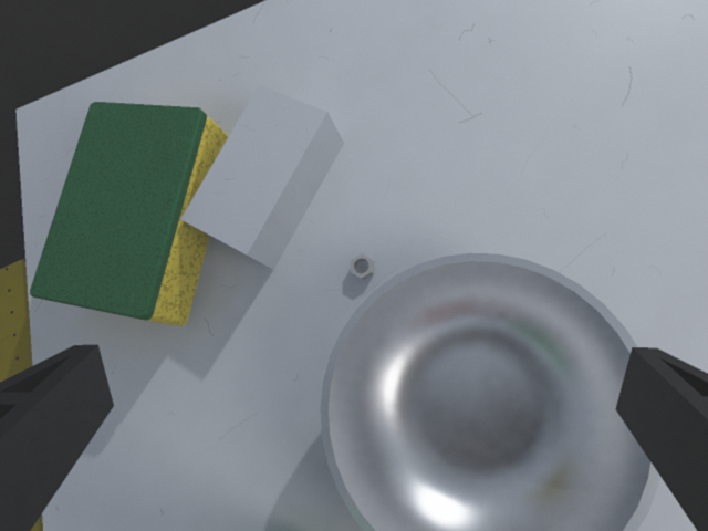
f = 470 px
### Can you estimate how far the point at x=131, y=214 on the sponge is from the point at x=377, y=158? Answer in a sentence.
Taking depth into account, the point at x=131, y=214 on the sponge and the point at x=377, y=158 are 0.114 metres apart.

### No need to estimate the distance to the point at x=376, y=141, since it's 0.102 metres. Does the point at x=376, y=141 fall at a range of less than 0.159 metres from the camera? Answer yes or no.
yes

